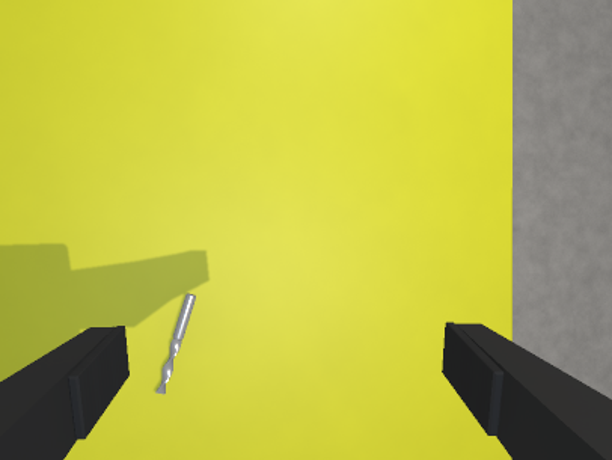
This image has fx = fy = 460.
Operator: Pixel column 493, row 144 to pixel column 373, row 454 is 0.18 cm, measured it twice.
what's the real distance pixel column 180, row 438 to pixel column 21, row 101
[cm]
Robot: ~25.7 cm
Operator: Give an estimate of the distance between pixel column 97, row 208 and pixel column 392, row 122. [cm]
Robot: ~23 cm
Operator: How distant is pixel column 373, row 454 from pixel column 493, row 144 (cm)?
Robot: About 27.1 cm, going by the photo. Is 0.18 cm a typo?
